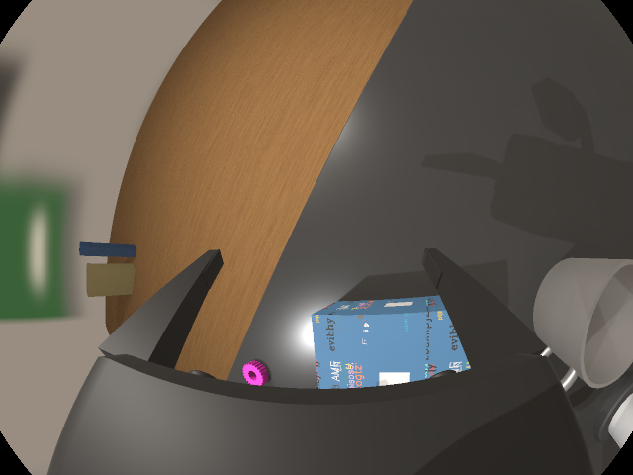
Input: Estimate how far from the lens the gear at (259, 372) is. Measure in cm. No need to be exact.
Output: Around 24 cm.
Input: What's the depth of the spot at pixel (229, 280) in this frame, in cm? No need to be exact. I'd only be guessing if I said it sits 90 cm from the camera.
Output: Around 150 cm.
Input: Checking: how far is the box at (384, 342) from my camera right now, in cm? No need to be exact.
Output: Around 14 cm.
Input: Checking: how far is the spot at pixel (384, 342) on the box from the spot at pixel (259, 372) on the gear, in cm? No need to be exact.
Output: Around 18 cm.
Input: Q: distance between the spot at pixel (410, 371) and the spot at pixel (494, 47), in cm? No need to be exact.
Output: Around 34 cm.
